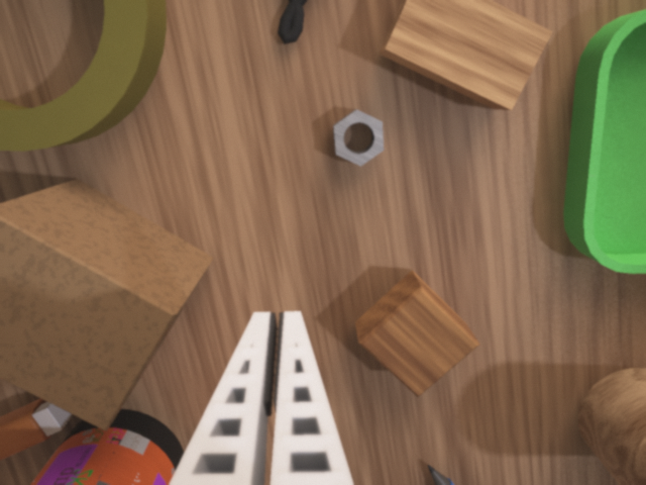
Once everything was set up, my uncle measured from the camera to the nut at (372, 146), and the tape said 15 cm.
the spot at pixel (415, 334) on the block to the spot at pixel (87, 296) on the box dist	9.2 cm
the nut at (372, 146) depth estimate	15 cm
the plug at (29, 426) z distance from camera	16.8 cm
